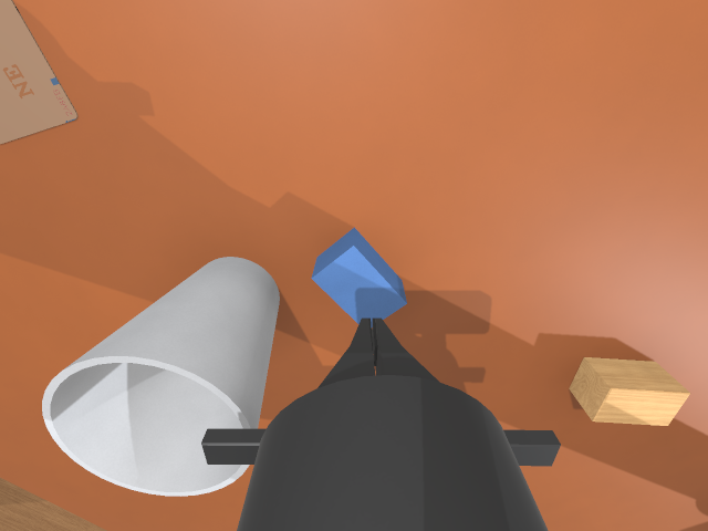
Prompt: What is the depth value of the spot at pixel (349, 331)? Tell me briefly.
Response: 9.7 in or so.

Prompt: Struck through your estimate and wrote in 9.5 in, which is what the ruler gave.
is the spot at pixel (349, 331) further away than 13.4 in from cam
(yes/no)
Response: No

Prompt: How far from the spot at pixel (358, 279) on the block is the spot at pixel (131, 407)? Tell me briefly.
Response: 5.1 in

